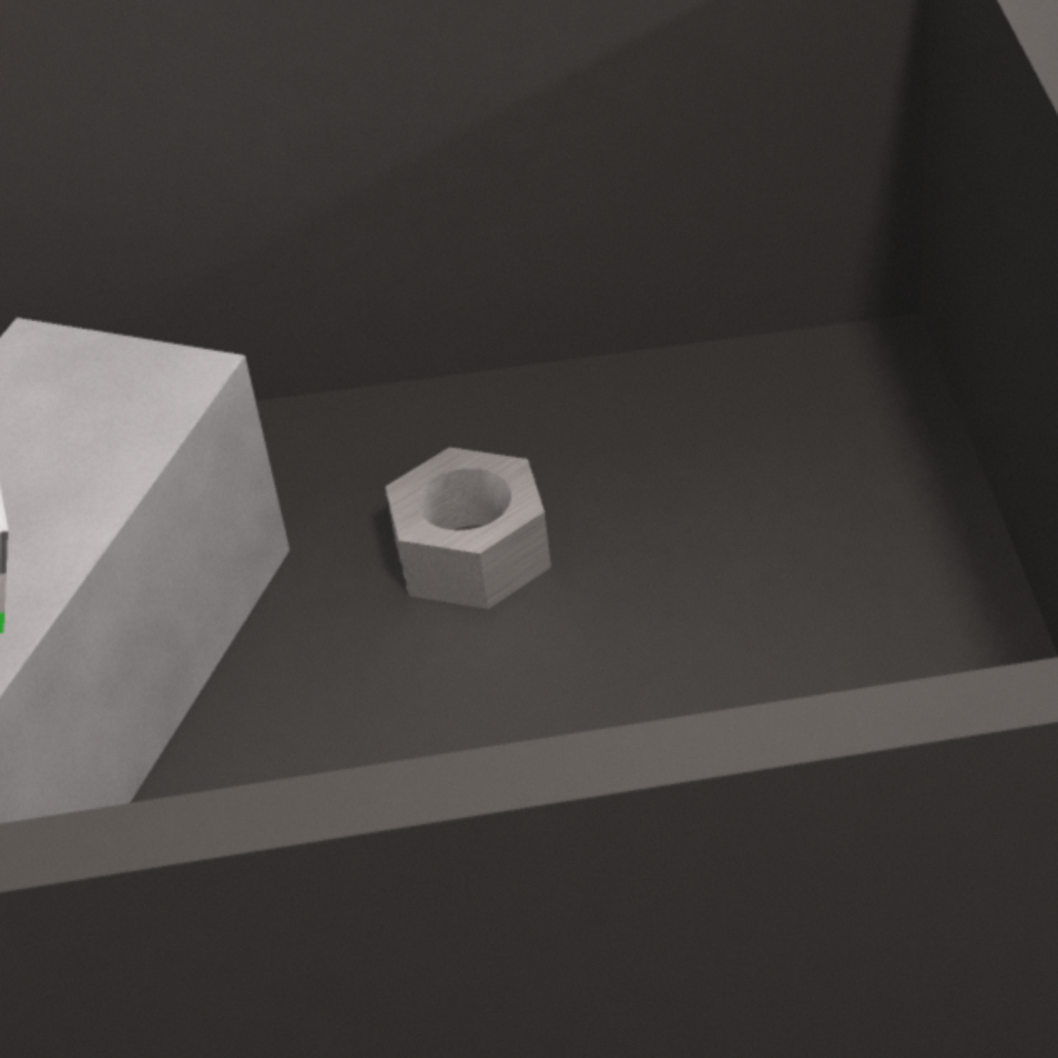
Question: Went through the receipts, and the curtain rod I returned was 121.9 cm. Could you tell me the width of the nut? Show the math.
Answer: Depth ≈ 49.3 cm
Endpoints: (396, 542), (543, 513)
Size in the image = √((543 − 396)² + (542 − 513)²) = 150 px
Focal length ≈ 2260 px
Real size = depth × size in the image / focal length = 49.3 × 150 / 2260 = 3.3 cm
